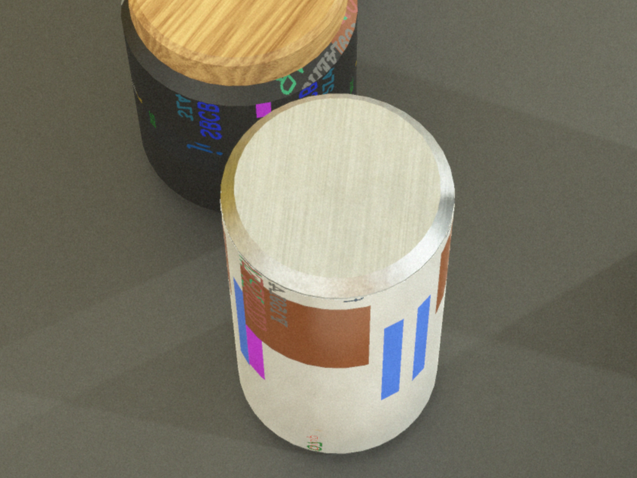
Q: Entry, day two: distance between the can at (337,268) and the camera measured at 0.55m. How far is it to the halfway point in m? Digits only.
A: 0.275
